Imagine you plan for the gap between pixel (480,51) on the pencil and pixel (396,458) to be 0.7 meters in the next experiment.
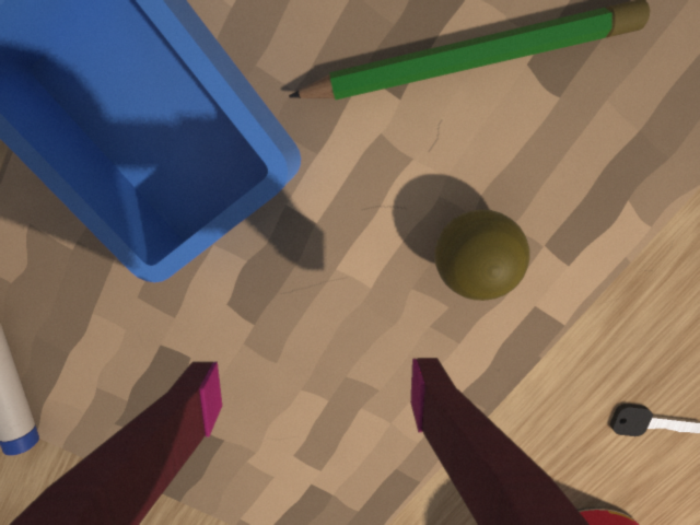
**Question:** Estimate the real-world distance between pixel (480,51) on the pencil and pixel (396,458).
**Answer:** 0.218 meters

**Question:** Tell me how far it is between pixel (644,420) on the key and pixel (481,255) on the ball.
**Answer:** 0.161 meters

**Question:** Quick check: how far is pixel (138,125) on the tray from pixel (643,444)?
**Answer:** 0.318 meters

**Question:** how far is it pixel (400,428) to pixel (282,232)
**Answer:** 0.132 meters

